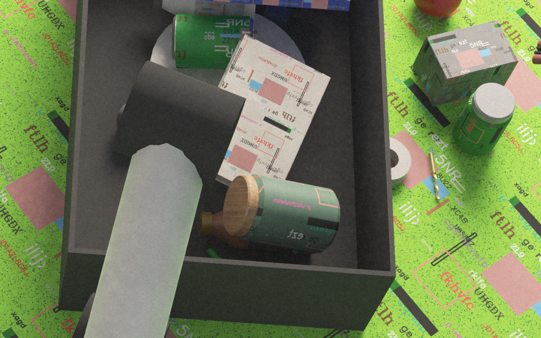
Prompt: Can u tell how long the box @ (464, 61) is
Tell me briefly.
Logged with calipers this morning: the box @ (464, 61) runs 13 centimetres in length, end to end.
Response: Along its longest axis, the box @ (464, 61) measures 13 centimetres.

